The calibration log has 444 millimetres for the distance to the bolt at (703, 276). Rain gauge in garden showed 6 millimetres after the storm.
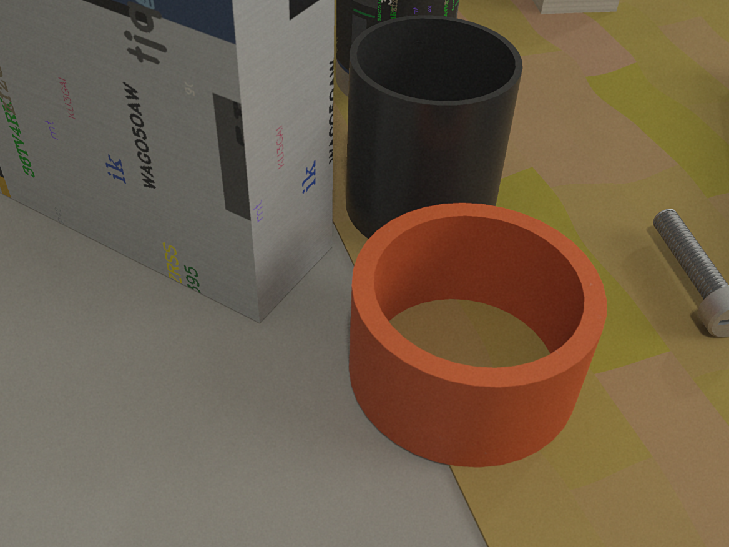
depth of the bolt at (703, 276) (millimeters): 444
